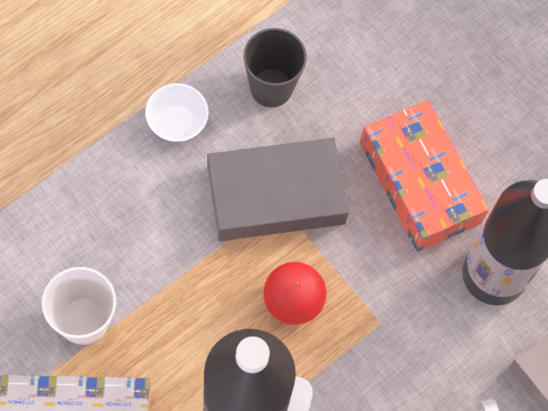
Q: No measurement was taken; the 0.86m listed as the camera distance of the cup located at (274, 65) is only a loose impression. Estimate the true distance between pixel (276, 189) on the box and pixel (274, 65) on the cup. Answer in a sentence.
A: The distance is about 0.2m.
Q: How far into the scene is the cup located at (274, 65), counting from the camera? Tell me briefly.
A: 2.03m, roughly.
